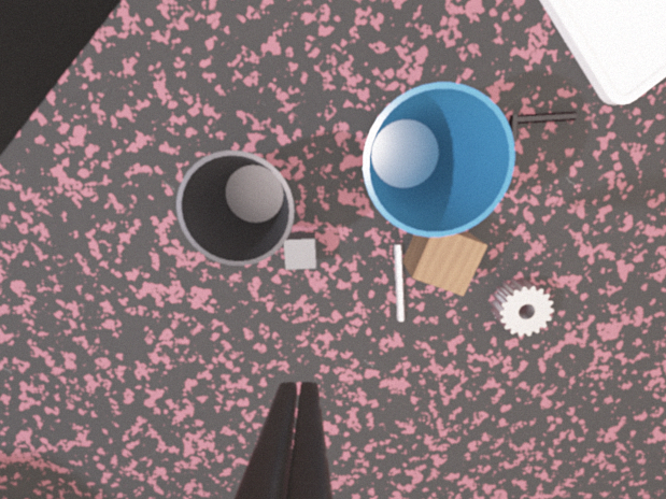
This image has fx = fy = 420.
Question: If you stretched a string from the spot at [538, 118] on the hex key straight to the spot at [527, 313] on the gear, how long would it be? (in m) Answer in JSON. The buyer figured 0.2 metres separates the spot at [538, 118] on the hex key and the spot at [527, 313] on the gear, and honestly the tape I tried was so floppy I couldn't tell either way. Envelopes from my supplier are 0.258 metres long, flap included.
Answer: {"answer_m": 0.16}

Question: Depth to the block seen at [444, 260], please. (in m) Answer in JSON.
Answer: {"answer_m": 0.316}

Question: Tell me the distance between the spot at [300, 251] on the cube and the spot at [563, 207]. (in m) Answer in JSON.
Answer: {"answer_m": 0.221}

